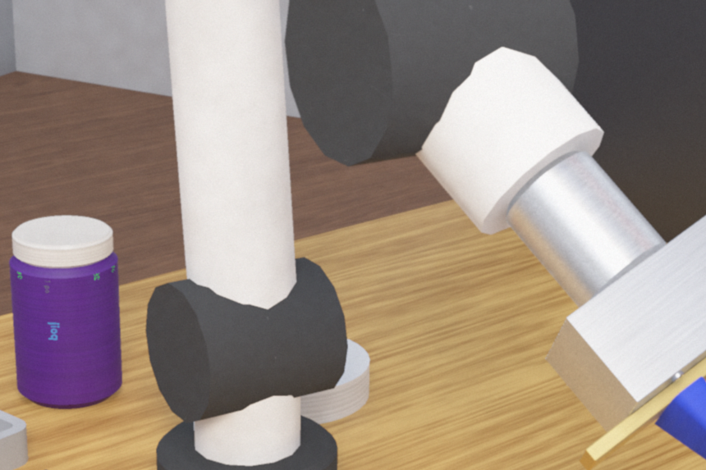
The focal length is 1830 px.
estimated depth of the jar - 1146 mm.
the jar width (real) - 66 mm.
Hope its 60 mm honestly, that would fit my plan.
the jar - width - 66 mm.
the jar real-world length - 124 mm.
